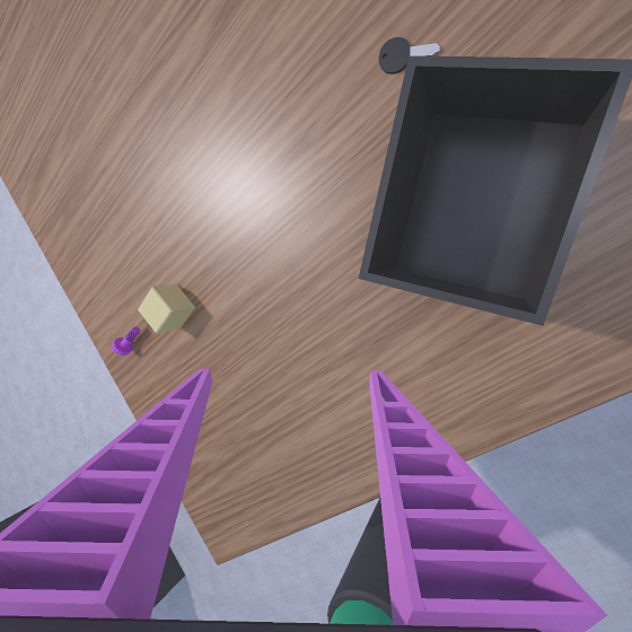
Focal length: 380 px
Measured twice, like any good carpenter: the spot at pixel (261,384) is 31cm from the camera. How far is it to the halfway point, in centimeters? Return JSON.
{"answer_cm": 15.5}

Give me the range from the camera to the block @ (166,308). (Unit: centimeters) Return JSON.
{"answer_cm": 30.5}

